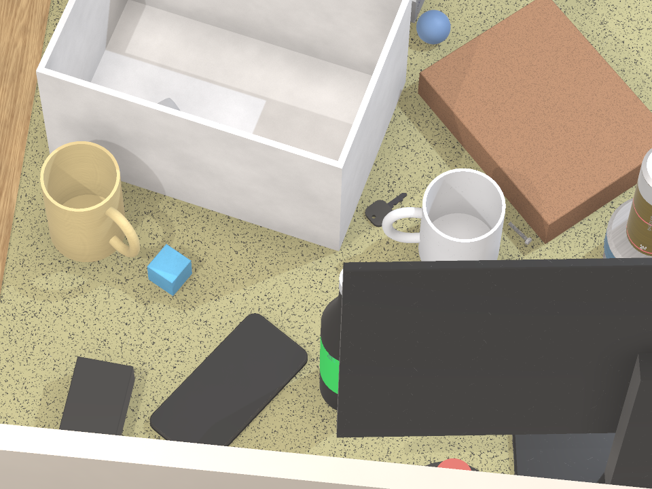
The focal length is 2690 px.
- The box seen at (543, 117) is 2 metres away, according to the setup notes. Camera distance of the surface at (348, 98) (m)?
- 2 metres.
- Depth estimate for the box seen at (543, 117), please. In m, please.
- 2 metres.
